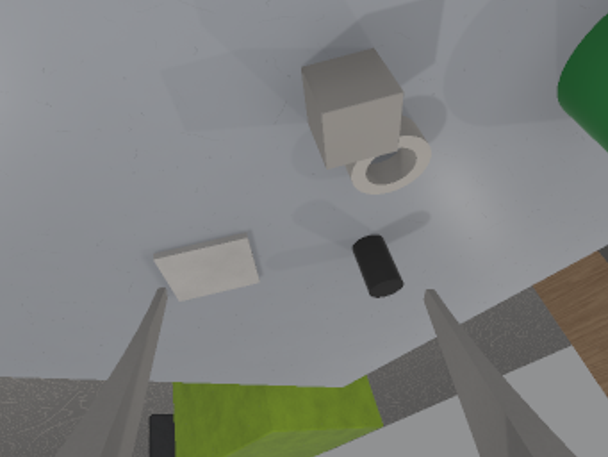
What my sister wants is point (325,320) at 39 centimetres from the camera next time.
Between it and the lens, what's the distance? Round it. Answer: Along the camera's viewing axis, point (325,320) is 48 centimetres out.
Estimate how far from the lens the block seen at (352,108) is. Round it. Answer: The block seen at (352,108) has a depth from the camera of 19 centimetres.
